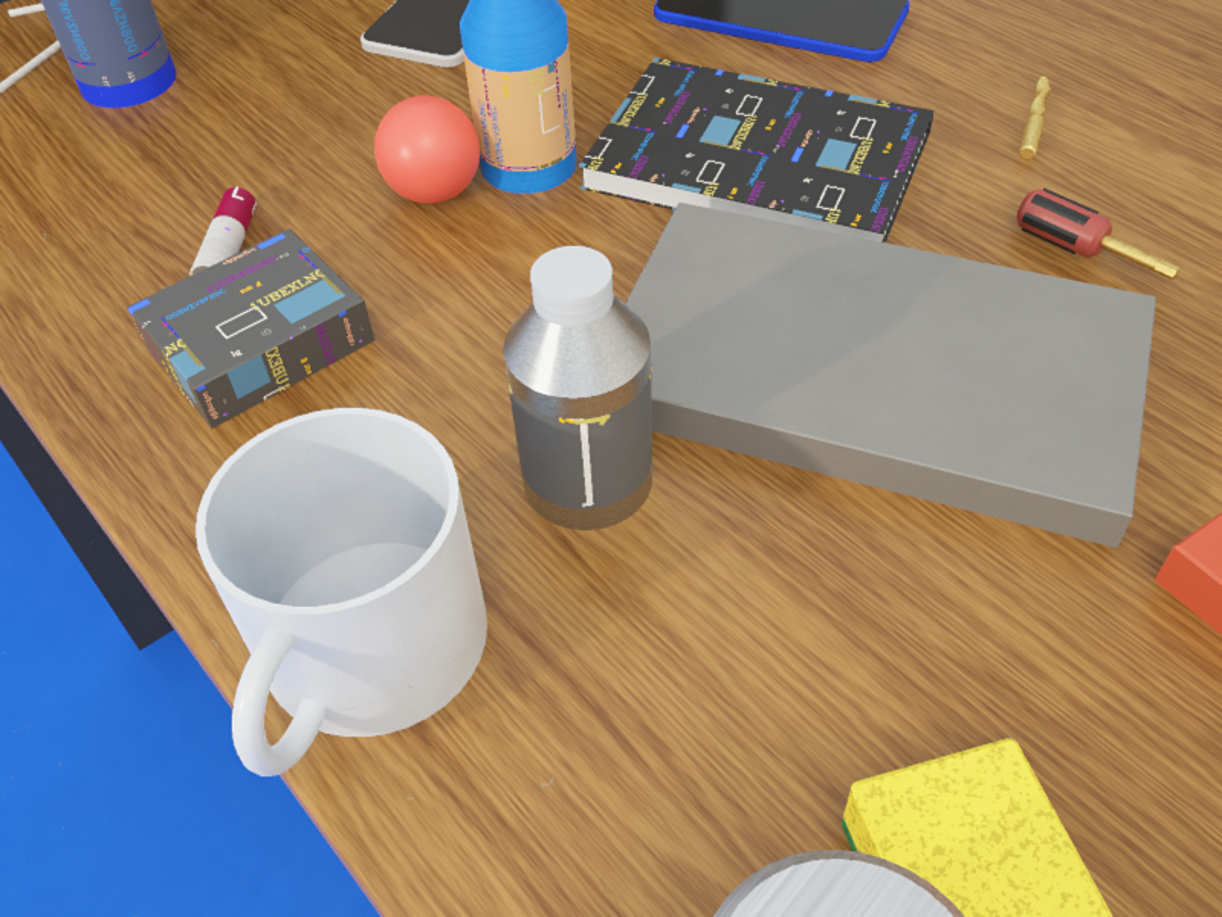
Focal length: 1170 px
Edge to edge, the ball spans 0.055 metres.
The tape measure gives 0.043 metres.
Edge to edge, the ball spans 0.043 metres.
